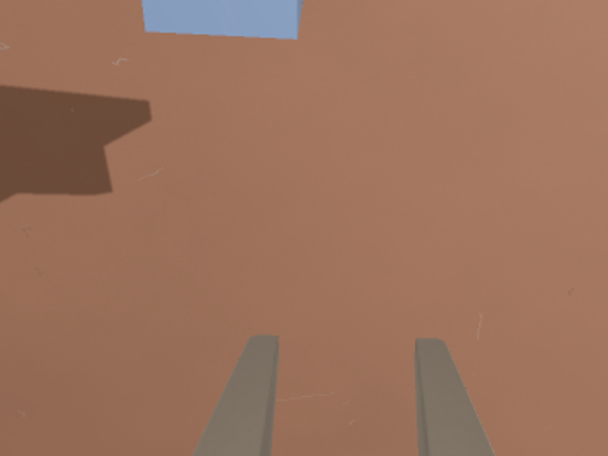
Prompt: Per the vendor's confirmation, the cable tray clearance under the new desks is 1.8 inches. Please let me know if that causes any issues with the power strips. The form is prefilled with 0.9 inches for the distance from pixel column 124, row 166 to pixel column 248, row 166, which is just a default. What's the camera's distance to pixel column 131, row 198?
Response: approximately 7.3 inches

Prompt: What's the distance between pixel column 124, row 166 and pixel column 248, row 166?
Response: approximately 1.1 inches

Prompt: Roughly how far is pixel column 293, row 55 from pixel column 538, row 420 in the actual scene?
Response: approximately 5.1 inches

